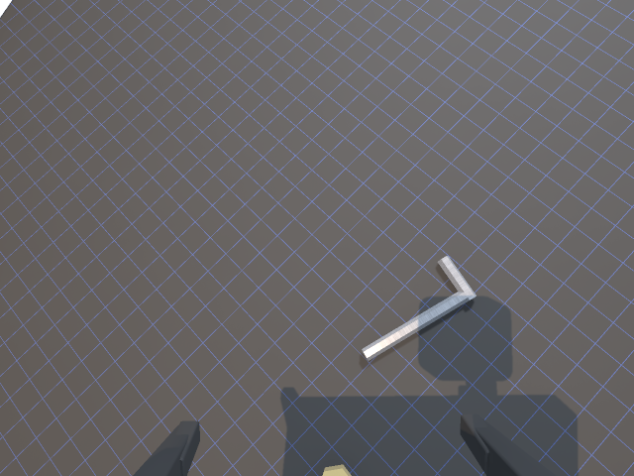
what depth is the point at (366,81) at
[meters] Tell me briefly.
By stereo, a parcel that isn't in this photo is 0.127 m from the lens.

Around 0.329 m.

